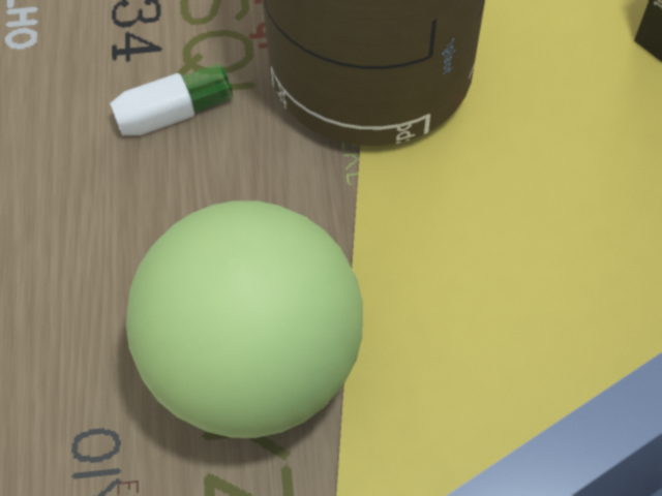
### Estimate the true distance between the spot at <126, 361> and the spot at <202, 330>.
~7.2 centimetres

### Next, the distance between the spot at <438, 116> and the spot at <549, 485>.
~18.9 centimetres

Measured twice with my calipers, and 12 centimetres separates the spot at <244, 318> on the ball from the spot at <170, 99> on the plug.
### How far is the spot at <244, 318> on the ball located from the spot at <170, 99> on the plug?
12 centimetres

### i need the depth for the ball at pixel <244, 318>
~25.6 centimetres

